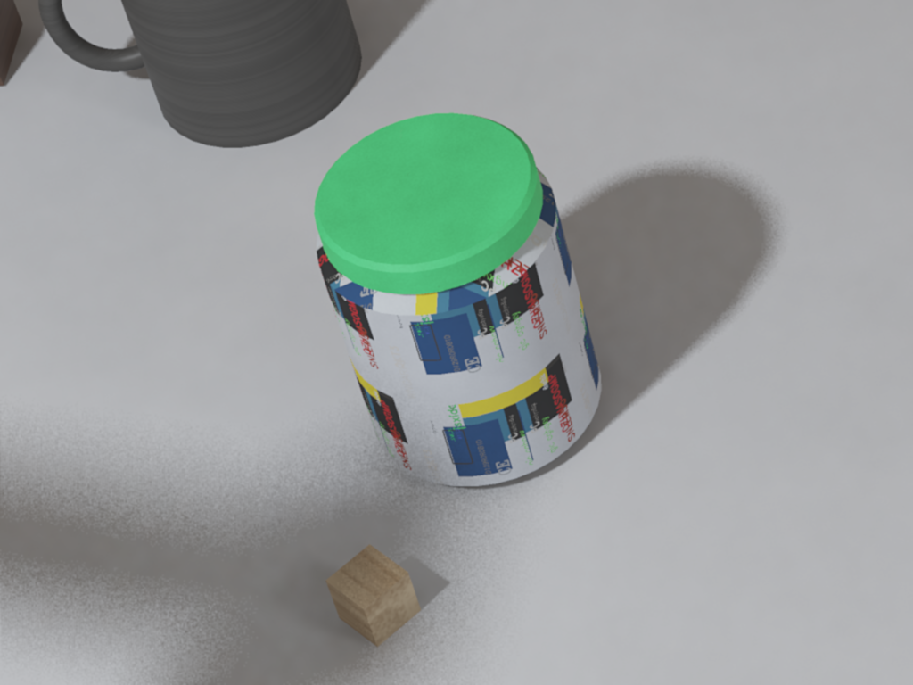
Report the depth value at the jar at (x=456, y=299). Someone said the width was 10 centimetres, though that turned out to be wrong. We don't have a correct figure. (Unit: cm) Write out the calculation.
Actual size ≈ 8.7 cm
Opposite edges: (341, 330), (572, 268)
Size in the image = √((572 - 341)² + (330 - 268)²) = 239 px
Focal length ≈ 3390 px
Distance from the camera = focal length · actual size / size in the image = 3390 · 8.7 / 239 = 123.4 cm
